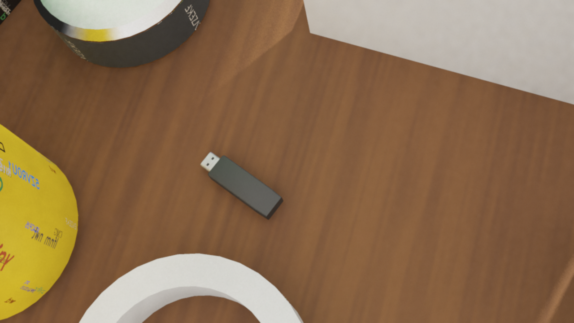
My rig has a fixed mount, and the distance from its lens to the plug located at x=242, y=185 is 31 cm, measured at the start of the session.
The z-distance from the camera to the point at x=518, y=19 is 26.5 cm.
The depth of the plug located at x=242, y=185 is 31 cm.
